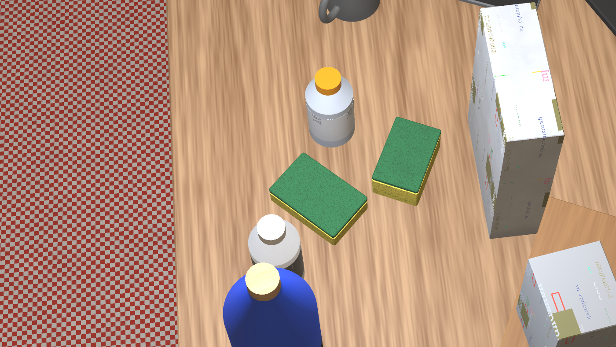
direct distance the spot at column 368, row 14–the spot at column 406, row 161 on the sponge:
23.4 centimetres.
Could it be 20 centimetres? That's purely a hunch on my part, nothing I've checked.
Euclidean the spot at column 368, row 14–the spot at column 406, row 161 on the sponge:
23.4 centimetres.
